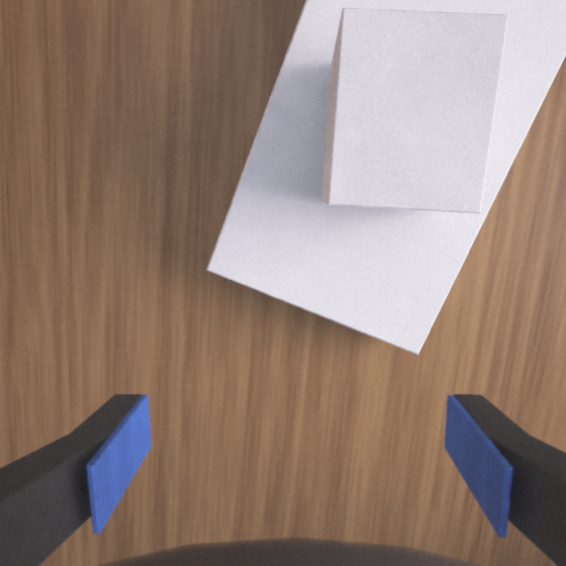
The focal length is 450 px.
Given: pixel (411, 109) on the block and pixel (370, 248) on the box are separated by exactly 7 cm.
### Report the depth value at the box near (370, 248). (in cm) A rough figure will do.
19 cm.

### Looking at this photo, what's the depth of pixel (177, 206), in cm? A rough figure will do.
21 cm.

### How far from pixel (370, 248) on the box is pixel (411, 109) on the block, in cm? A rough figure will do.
7 cm.

